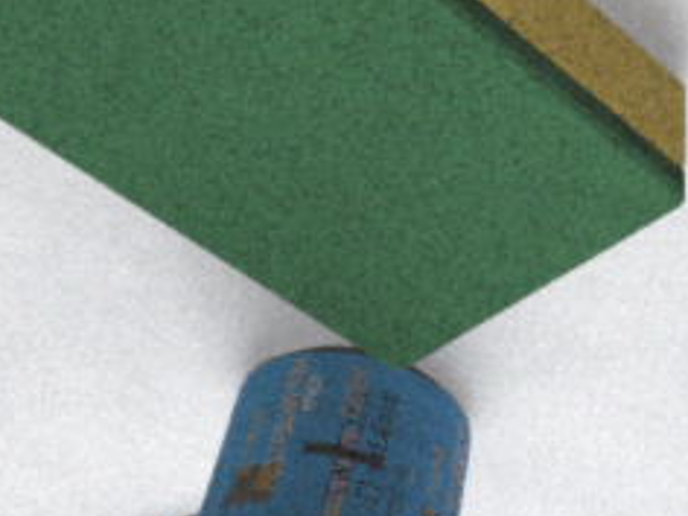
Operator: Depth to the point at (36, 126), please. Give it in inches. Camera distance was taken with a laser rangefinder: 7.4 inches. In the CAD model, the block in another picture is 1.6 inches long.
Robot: 7.4 inches.
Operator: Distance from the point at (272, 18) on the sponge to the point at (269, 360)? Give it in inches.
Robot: ~4.4 inches.
